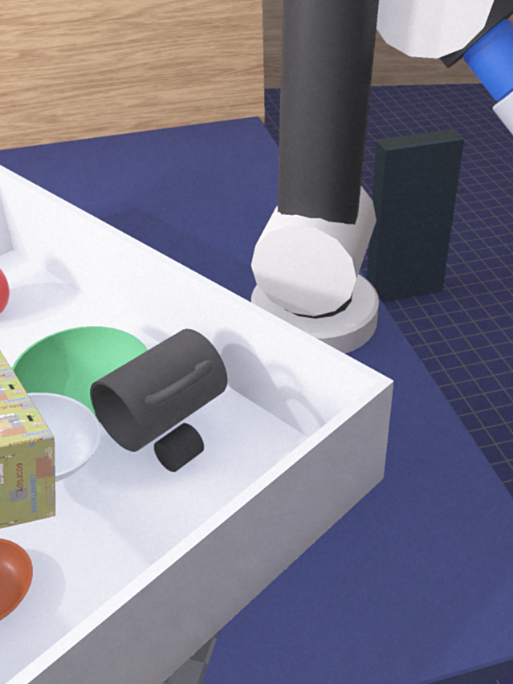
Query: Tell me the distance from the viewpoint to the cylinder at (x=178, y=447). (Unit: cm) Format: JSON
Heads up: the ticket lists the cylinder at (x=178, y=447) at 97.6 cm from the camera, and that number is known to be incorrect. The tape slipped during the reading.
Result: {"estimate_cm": 74.8}
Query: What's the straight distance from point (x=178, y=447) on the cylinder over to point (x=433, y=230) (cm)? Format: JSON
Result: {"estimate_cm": 142.2}
